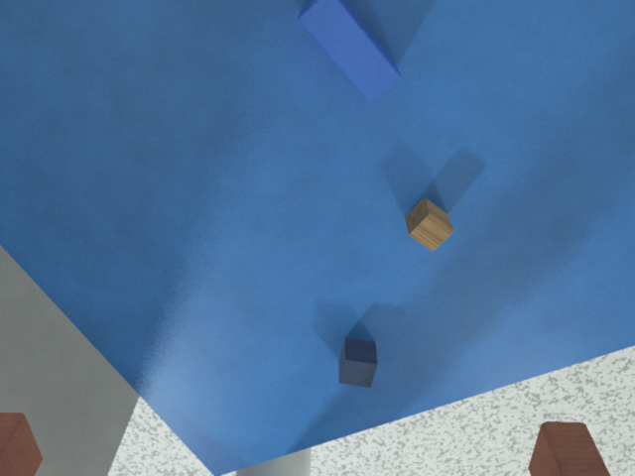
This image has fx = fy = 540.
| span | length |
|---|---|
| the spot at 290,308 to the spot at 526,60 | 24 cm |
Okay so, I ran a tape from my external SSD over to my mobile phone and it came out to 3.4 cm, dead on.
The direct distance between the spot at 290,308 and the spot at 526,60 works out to 24 cm.
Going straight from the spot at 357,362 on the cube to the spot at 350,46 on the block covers 23.4 cm.
